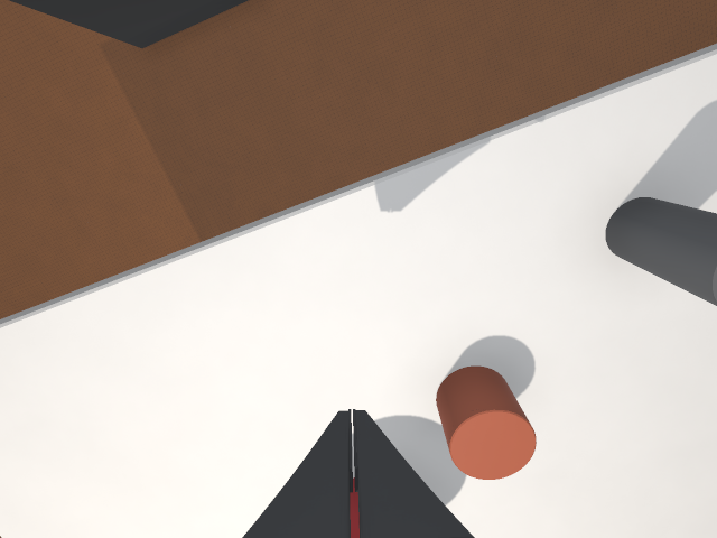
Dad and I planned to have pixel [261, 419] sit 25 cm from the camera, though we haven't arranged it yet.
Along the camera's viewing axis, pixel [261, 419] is 29.3 cm out.
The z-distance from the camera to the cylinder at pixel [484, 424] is 23.7 cm.
